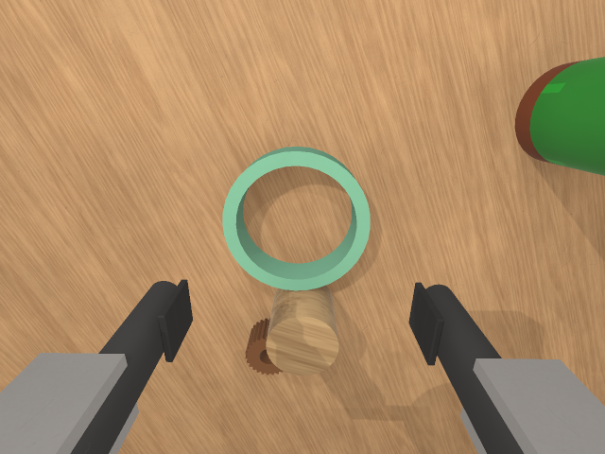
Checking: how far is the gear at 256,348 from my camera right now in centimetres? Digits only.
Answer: 23.9
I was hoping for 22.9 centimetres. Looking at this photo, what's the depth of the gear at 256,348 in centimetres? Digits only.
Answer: 23.9
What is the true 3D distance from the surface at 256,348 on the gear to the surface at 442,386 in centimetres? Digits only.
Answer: 16.6
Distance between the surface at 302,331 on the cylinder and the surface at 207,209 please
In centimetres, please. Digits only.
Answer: 10.5
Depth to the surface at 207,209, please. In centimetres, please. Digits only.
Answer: 22.7
